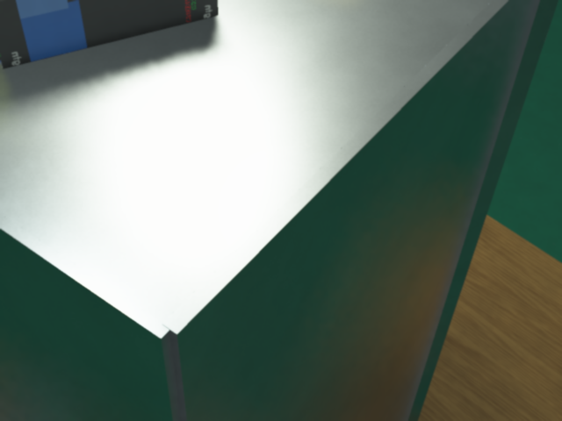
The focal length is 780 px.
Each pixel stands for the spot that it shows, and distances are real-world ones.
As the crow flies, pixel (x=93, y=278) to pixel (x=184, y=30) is 12.8 cm.
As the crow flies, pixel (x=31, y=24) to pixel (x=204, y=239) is 11.3 cm.
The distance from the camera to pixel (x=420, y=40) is 31.7 cm.
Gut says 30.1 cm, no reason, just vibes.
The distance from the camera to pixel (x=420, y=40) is 31.7 cm.
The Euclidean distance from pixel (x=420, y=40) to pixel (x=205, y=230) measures 13.1 cm.
